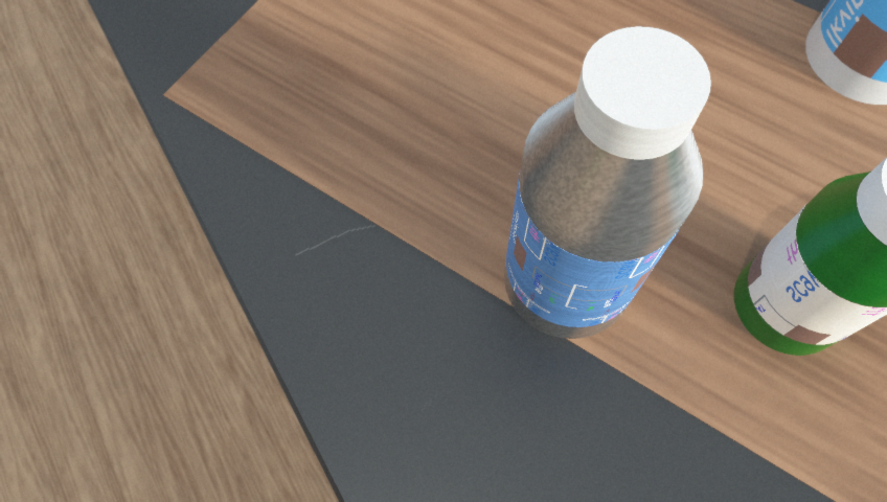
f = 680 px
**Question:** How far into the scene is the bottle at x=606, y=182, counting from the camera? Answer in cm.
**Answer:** It's roughly 17.5 centimetres from the lens.

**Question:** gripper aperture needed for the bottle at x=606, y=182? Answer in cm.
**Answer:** 5 centimetres wide.

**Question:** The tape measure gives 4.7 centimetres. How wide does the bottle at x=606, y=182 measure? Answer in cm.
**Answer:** 4.7 centimetres

